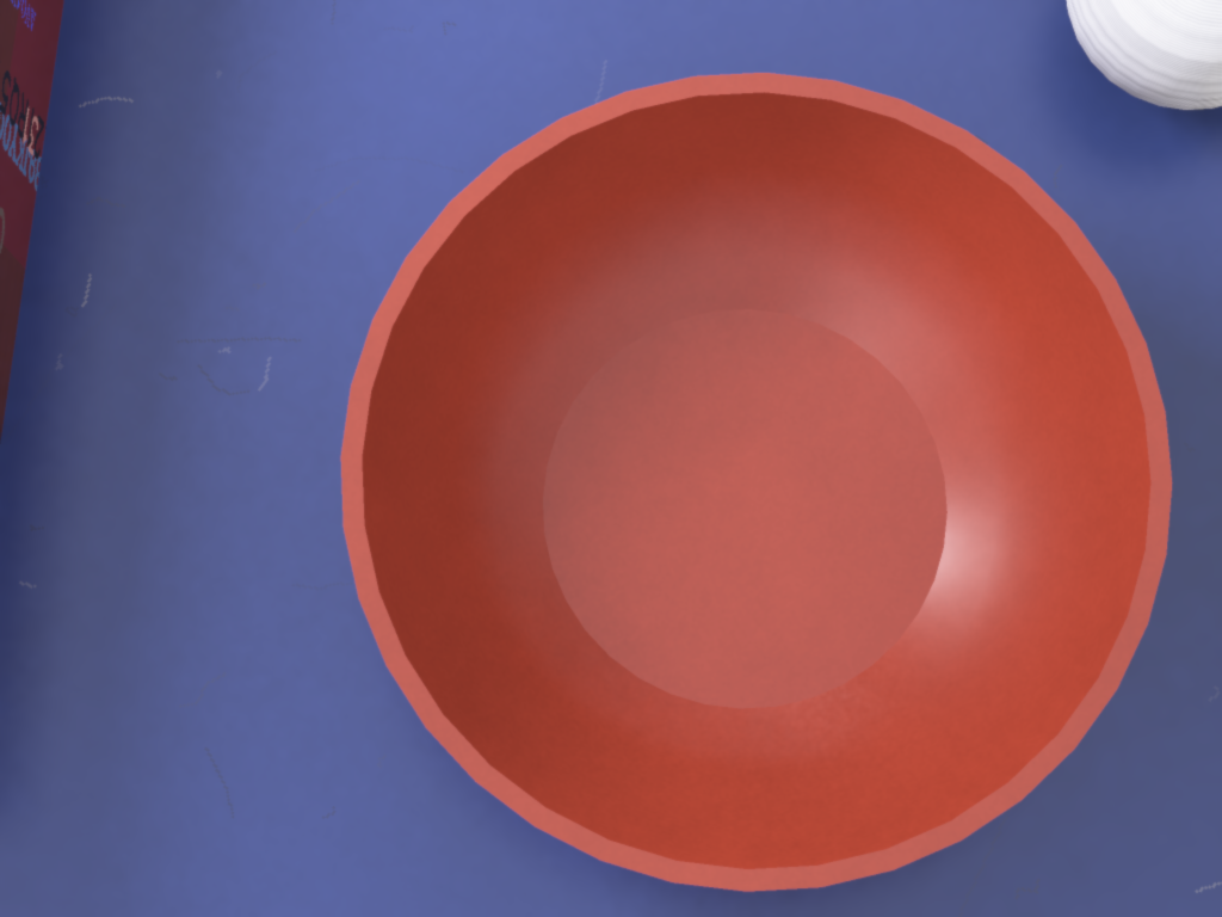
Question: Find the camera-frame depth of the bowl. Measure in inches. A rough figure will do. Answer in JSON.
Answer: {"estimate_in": 16}

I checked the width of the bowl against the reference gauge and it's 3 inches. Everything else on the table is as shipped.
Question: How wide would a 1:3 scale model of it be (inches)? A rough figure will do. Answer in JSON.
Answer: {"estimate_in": 1}

